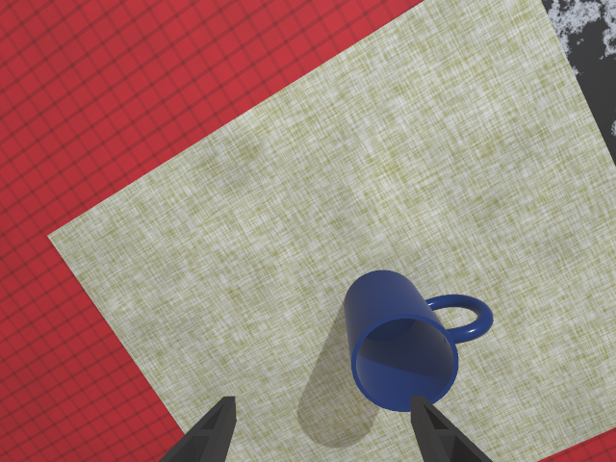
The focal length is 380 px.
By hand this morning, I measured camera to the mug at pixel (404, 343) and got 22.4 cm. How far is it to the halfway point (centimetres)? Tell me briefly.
That would be 11.2 cm.
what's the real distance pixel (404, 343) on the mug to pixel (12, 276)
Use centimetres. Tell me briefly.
The Euclidean distance from pixel (404, 343) on the mug to pixel (12, 276) measures 24.8 cm.
